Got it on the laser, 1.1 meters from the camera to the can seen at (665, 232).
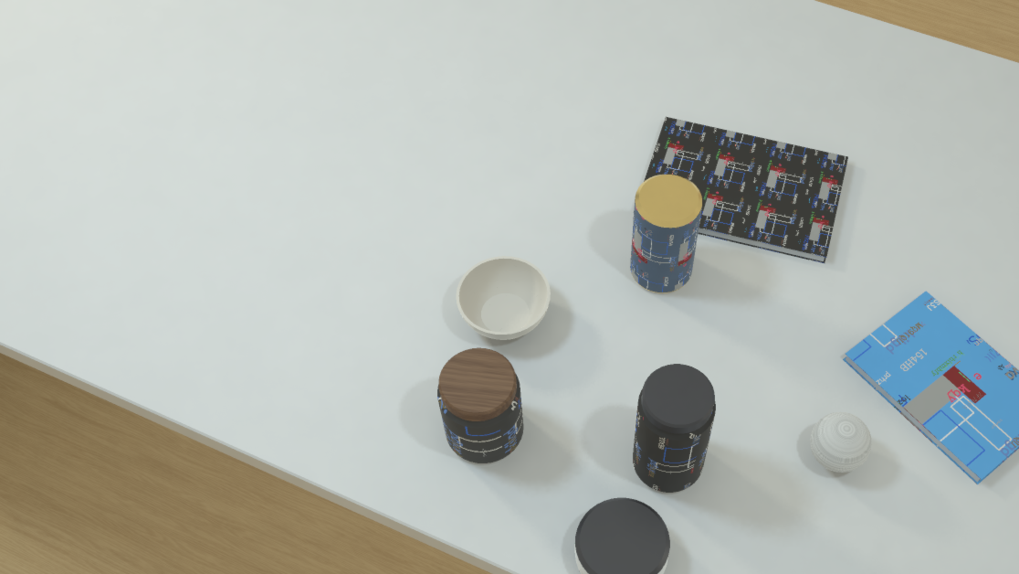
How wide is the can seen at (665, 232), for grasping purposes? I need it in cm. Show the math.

Depth = 110.0 cm (as stated)
Edge pixels: (633, 231), (697, 235)
Size in pixels = sqrt((697 - 633)^2 + (235 - 231)^2) = 64 px
Focal length: about 1130 px
Real size = depth * size in pixels / focal length = 110.0 * 64 / 1130 = 6.2 cm
